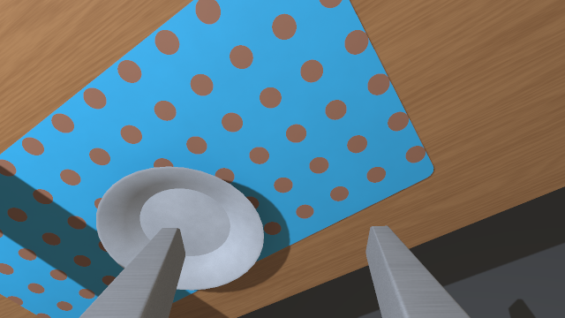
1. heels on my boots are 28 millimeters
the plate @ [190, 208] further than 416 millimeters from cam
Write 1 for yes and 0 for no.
0
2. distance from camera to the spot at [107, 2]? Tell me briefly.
256 millimeters or so.
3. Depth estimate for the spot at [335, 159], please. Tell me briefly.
Depth: 332 millimeters.
